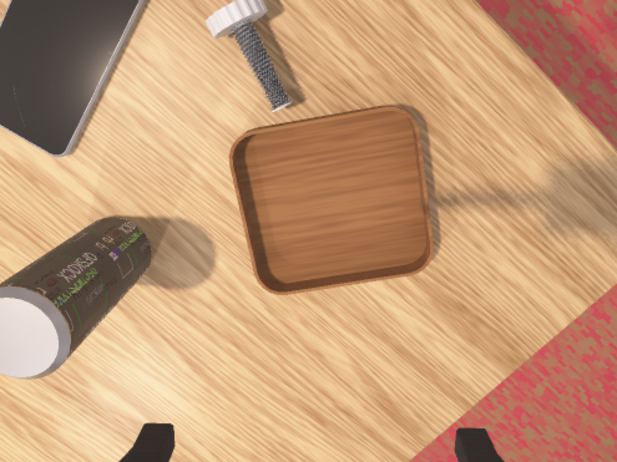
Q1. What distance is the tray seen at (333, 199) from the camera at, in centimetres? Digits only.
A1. 37.6

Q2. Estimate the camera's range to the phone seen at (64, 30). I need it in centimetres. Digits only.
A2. 34.4

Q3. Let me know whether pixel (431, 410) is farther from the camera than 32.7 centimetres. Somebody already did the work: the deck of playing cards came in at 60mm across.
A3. yes

